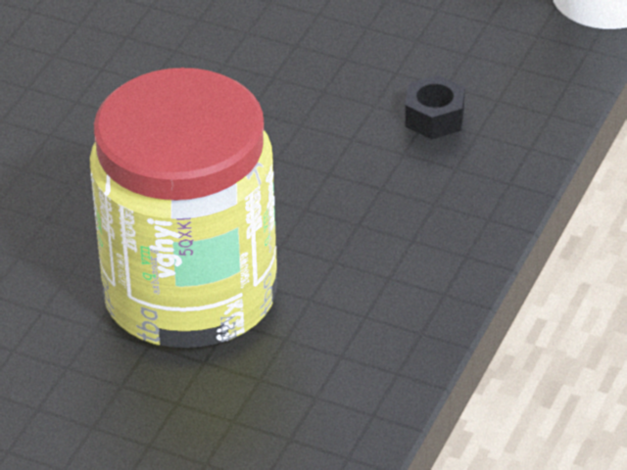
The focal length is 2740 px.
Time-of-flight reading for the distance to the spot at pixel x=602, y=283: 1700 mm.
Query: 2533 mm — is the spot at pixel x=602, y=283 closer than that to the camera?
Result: yes
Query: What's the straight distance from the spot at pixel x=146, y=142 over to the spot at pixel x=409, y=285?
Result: around 105 mm
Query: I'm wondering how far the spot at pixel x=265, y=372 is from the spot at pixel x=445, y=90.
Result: around 133 mm
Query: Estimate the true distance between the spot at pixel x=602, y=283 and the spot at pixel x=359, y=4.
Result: around 782 mm
